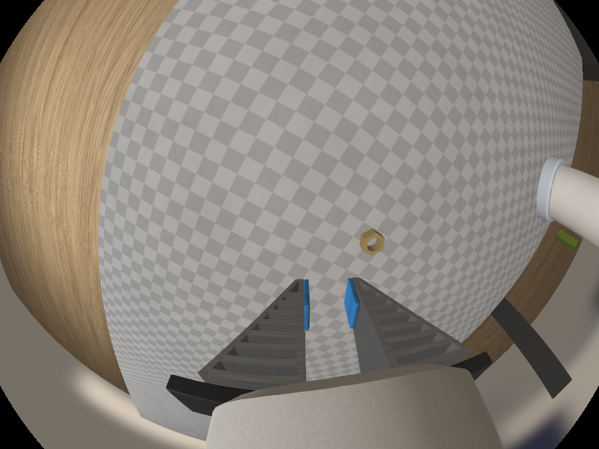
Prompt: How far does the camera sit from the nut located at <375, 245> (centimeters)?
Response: 15 centimeters.

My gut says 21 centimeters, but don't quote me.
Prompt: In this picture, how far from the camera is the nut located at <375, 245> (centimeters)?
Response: 15 centimeters.

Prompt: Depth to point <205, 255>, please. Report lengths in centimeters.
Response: 15.1 centimeters.

